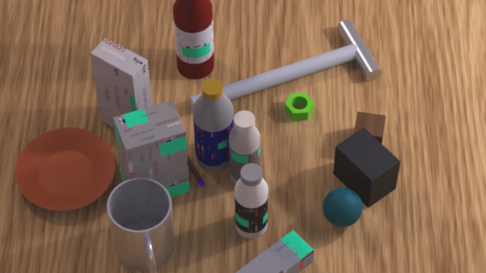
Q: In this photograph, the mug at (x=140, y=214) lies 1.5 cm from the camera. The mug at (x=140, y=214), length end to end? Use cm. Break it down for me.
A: 1.5 cm can't be right, so I'll go by the picture.
Depth ≈ 183.9 cm
Opposite edges: (135, 178), (147, 270)
Size in pixels = √((147 - 135)² + (270 - 178)²) = 93 px
Focal length ≈ 1290 px
Real size = depth · size in pixels / focal length = 183.9 · 93 / 1290 = 13.3 cm
